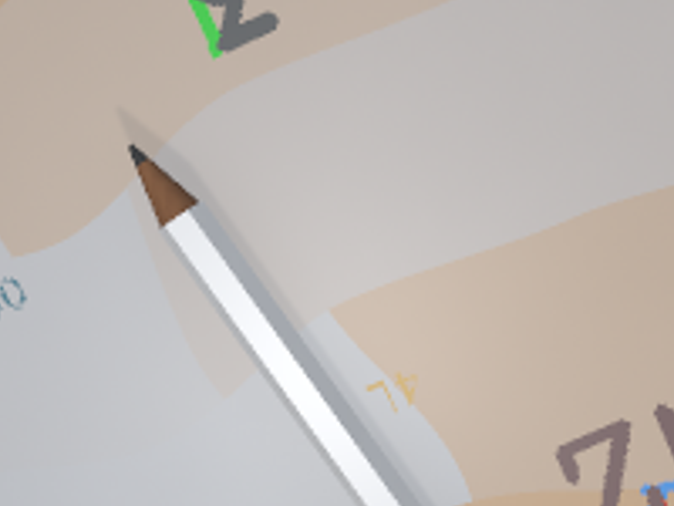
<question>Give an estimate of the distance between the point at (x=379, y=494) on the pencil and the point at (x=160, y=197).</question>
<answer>~6.3 cm</answer>
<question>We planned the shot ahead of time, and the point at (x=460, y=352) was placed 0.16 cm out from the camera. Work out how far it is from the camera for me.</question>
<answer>About 23.3 cm, going by the photo. Is 0.16 cm a typo?</answer>
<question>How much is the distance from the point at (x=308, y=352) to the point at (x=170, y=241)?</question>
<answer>~3 cm</answer>
